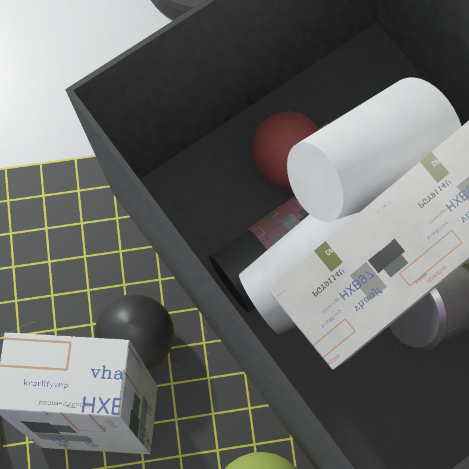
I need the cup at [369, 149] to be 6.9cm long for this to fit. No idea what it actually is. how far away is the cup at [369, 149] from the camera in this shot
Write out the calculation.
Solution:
Actual span: about 13.3 cm
Edge pixels: (296, 197), (449, 103)
Apparent span = sqrt((449 - 296)^2 + (197 - 103)^2) = 180 px
Focal length: about 1330 px
Distance from the camera = focal length * actual span / apparent span = 1330 * 13.3 / 180 = 98.3 cm
